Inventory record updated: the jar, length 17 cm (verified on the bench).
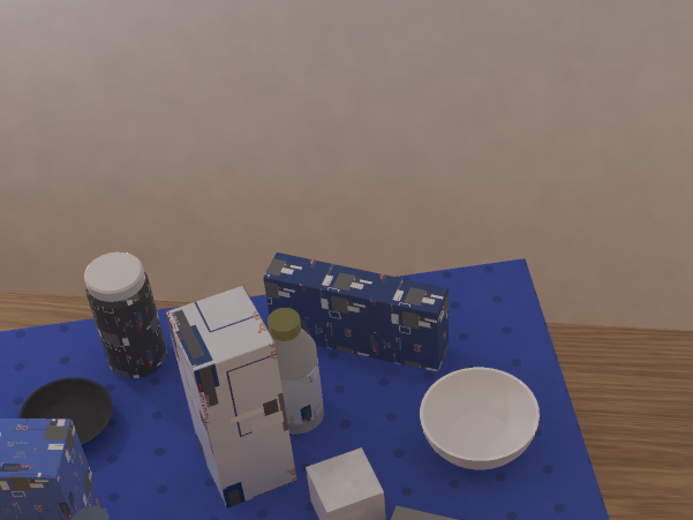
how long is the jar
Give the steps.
Physical size = 17.0 cm (given)
No estimate is needed, so the answer is 17.0 cm.
